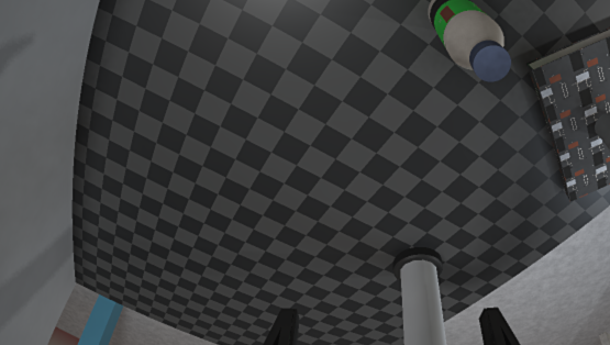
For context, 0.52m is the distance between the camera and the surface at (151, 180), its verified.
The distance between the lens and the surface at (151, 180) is 0.52m.
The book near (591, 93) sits 0.32m from the camera.
